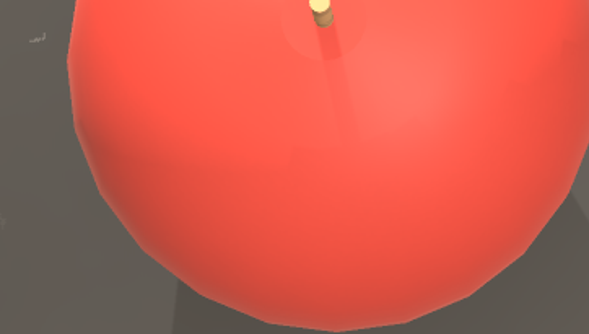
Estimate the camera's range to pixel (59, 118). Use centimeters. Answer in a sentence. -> Pixel (59, 118) is at a depth of 33.6 cm.
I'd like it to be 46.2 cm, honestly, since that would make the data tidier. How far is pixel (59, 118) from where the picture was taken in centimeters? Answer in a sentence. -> Seen from the camera, pixel (59, 118) lies at a depth of 33.6 cm.
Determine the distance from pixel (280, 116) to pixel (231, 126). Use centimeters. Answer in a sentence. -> Between pixel (280, 116) and pixel (231, 126), the distance is 0.7 cm.
